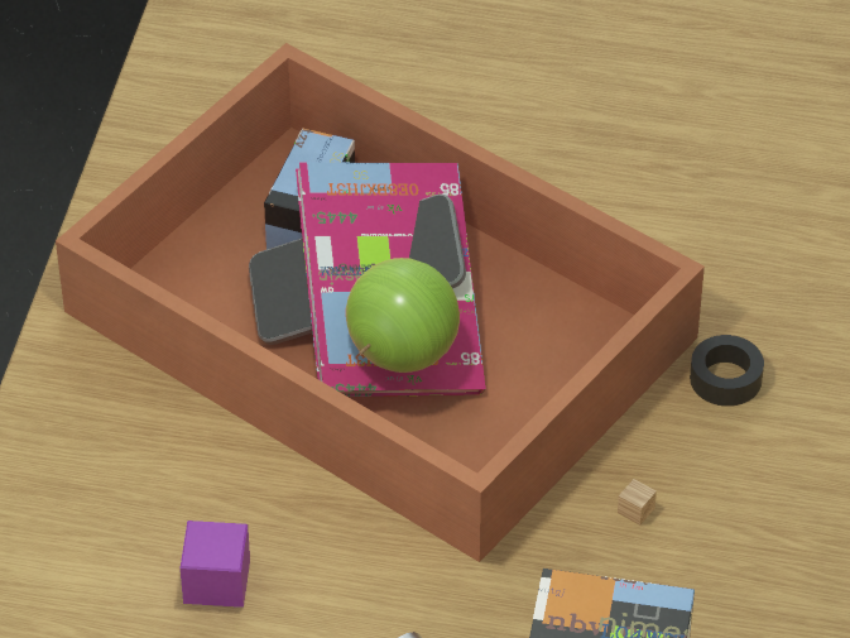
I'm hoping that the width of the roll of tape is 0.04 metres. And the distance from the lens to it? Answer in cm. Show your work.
True size ≈ 4.9 cm
Edge pixels: (691, 367), (762, 374)
Size in pixels = √((762 − 691)² + (374 − 367)²) = 71 px
Focal length ≈ 3210 px
Distance from the camera = focal length × true size / size in pixels = 3210 × 4.9 / 71 = 221.5 cm
